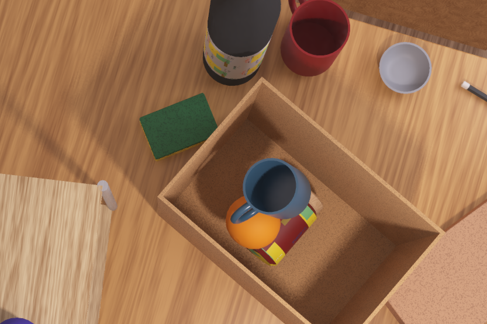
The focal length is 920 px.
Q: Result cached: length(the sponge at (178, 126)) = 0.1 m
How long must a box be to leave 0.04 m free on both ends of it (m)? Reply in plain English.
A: It works out to 0.18 m.
